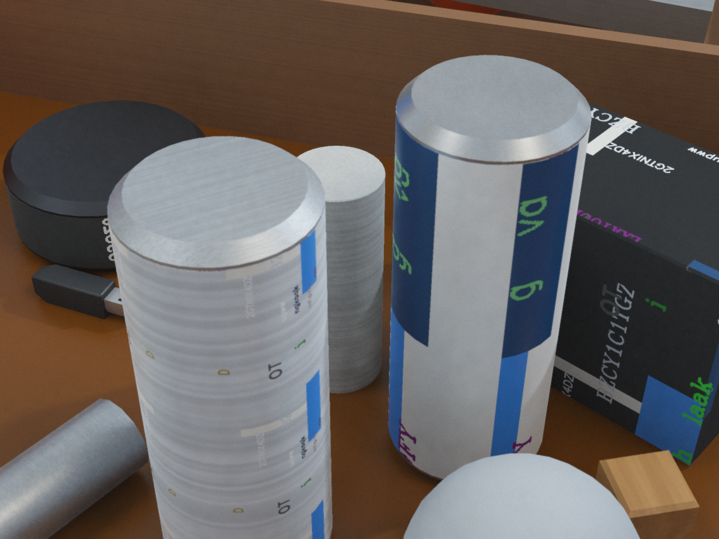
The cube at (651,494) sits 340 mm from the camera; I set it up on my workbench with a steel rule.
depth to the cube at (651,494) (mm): 340
